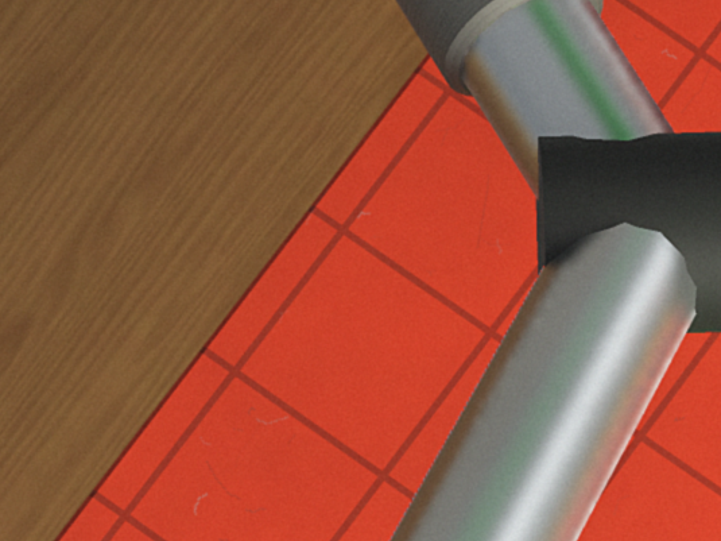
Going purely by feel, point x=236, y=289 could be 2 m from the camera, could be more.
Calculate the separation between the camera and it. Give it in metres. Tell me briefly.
Estimated at 2.4 m.
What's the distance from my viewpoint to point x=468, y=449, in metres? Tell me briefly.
1.2 m or so.
